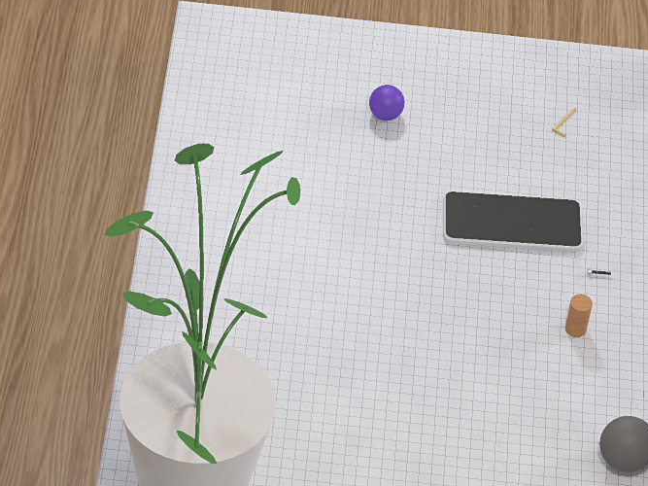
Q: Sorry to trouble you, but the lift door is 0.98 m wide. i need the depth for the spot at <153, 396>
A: roughly 2.56 m
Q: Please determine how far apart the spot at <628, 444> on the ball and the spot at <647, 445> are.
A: roughly 0.02 m
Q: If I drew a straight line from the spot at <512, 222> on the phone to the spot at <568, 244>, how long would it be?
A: roughly 0.07 m
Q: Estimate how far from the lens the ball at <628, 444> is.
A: roughly 2.67 m
